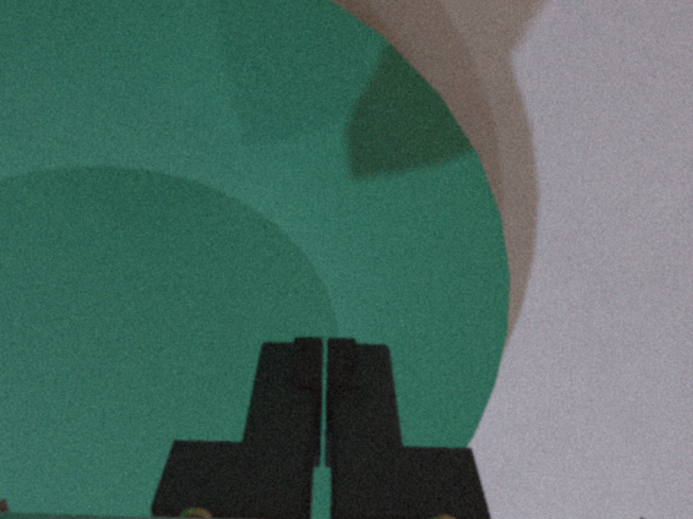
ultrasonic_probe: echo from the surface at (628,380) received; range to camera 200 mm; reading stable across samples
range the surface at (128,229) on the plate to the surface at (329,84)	45 mm
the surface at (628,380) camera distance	200 mm
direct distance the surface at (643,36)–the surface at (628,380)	102 mm
